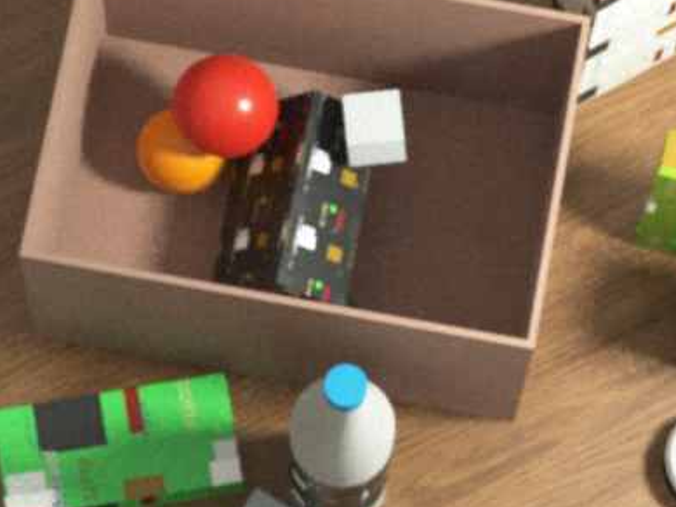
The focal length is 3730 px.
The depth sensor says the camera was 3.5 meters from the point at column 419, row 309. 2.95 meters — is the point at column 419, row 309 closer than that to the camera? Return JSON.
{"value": false}
